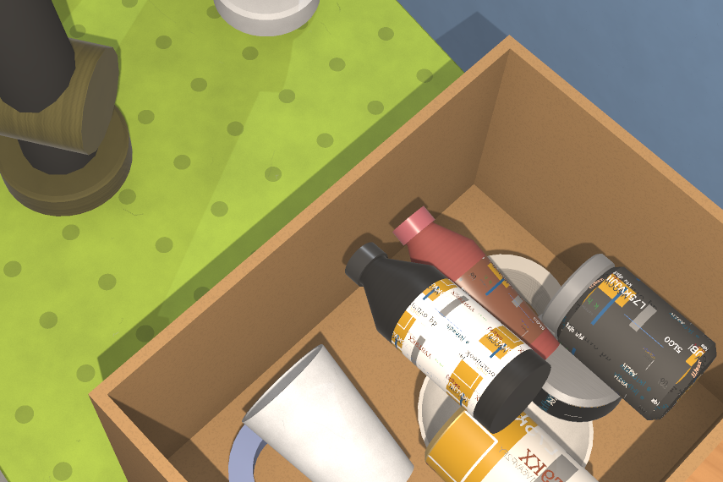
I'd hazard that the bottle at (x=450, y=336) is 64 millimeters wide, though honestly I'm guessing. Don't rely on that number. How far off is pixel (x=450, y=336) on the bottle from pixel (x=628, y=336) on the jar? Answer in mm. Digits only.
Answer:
137
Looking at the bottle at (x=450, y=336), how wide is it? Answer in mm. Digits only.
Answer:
59
